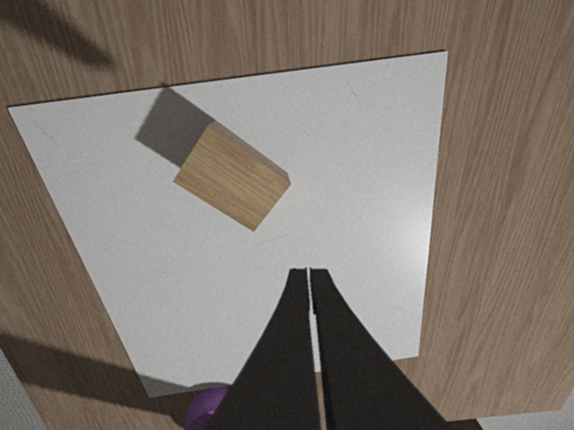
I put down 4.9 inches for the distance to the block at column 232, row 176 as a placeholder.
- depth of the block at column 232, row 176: 6.6 inches.
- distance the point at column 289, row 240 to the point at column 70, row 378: 9.9 inches.
